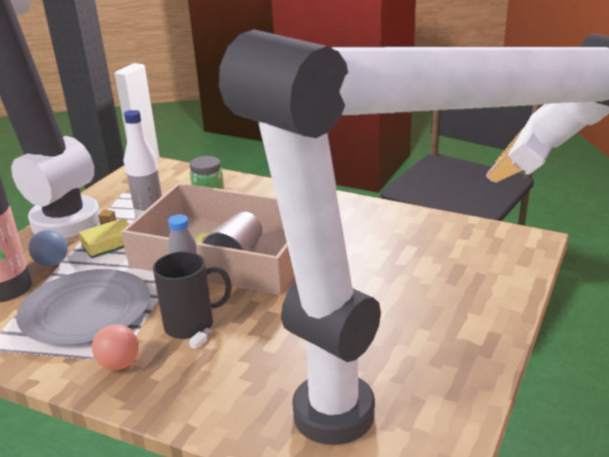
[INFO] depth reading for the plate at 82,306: 48.5 inches
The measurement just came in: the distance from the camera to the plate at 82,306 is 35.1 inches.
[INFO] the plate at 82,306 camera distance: 35.1 inches
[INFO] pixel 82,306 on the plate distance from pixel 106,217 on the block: 7.9 inches
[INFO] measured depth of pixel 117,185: 46.5 inches
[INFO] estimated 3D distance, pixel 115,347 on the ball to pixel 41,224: 13.4 inches
